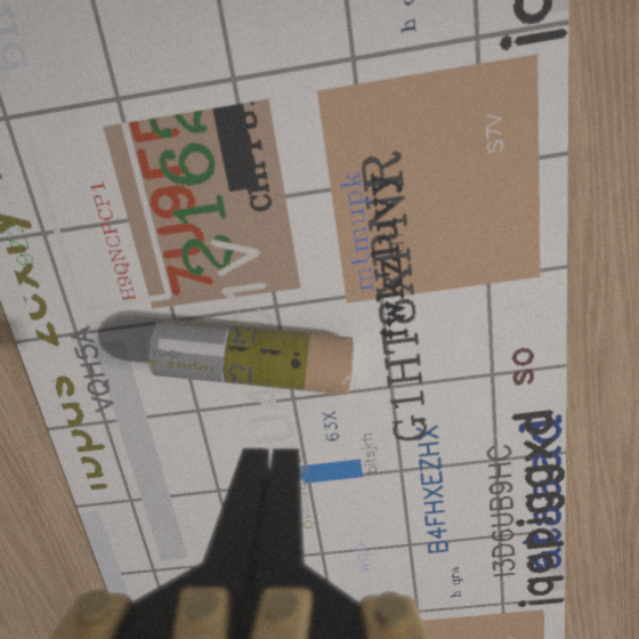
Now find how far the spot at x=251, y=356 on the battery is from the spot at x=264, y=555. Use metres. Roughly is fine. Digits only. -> 0.1
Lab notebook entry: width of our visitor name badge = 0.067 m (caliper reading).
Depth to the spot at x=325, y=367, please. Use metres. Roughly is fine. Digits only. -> 0.18
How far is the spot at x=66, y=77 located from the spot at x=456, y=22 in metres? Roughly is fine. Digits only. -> 0.13
